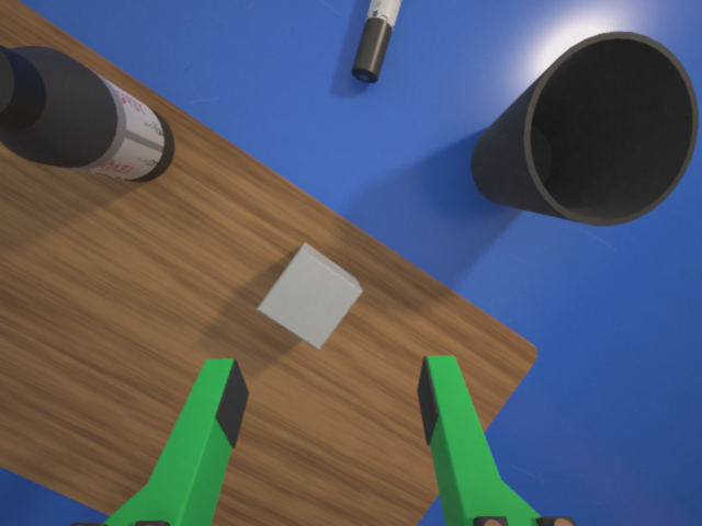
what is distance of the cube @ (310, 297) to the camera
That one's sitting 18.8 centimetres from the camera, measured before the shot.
18.8 centimetres
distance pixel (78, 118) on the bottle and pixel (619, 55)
25.1 centimetres
